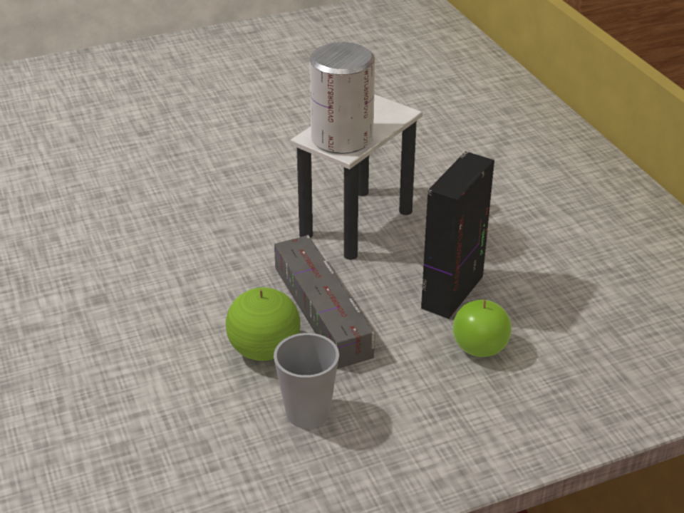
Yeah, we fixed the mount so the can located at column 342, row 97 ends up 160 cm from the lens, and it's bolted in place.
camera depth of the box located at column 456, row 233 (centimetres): 155.5
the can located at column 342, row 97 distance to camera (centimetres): 160
